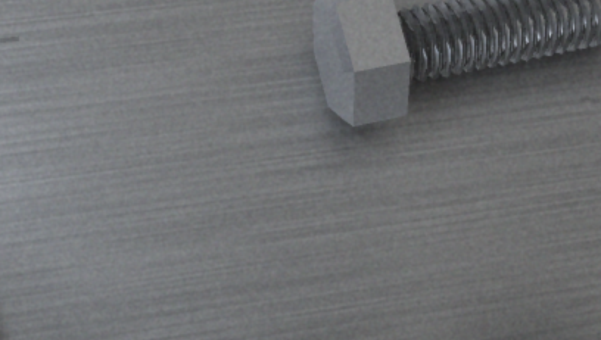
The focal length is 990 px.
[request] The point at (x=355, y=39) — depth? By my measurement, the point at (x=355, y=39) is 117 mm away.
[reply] 117 mm
